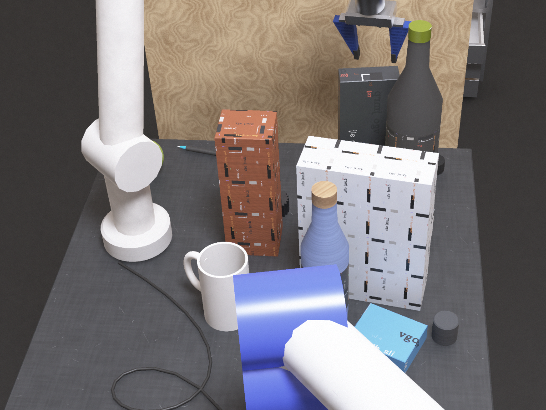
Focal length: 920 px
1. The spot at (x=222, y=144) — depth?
approx. 119.6 cm
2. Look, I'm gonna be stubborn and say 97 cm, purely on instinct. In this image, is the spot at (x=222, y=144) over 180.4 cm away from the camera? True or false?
false
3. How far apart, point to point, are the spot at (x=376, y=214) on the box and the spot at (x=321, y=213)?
approx. 9.3 cm
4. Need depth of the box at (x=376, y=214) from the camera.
approx. 114.1 cm
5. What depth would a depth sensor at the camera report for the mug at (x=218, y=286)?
approx. 116.5 cm
